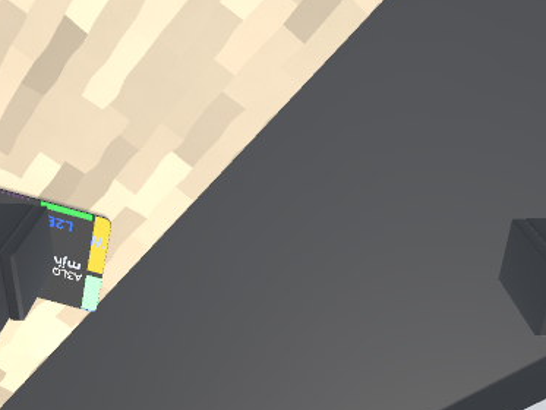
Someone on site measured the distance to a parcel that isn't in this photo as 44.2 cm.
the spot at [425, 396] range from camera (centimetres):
28
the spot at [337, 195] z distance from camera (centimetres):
22.2
